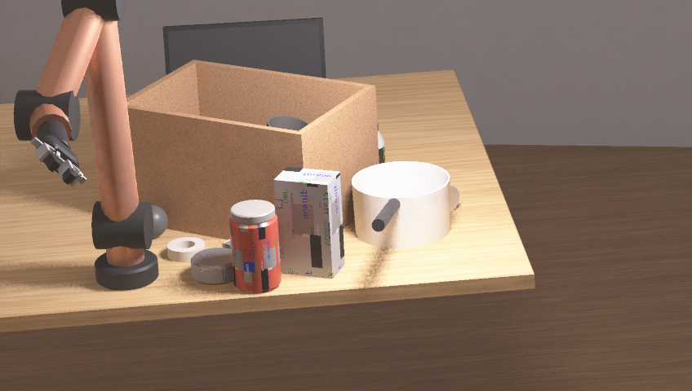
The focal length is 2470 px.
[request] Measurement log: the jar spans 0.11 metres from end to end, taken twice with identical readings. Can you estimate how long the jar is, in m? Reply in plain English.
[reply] 0.11 metres end to end.
